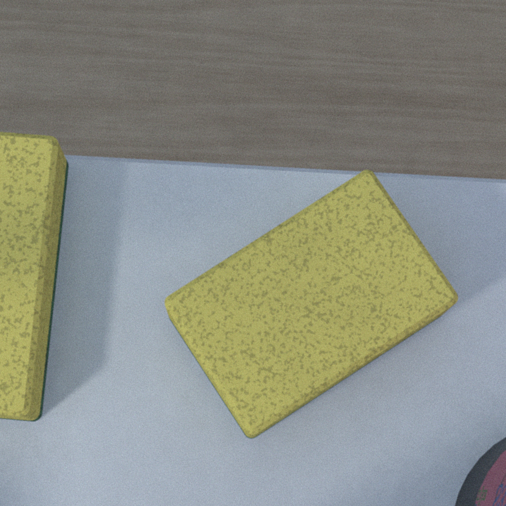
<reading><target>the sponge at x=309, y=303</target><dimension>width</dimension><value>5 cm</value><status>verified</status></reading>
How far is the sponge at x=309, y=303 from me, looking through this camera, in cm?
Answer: Relative to the camera, the sponge at x=309, y=303 sits at a depth of 39 cm.
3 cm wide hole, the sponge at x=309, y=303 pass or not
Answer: no
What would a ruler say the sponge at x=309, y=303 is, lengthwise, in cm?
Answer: The overall length of the sponge at x=309, y=303 works out to 8 cm.
